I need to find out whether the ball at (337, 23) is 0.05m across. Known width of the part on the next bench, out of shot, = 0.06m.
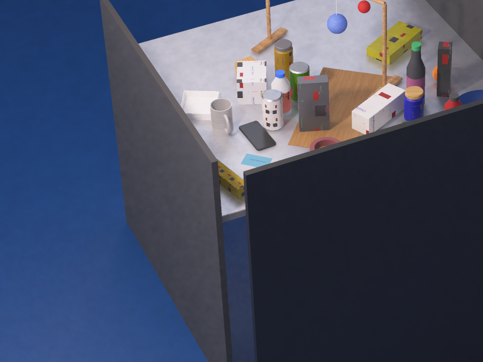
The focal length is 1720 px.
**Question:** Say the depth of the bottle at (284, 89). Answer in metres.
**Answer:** 5.49

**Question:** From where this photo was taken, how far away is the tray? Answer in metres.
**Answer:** 5.62

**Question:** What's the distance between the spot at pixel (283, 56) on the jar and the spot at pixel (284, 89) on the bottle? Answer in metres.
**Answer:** 0.18

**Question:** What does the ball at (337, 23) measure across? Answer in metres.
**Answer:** 0.06

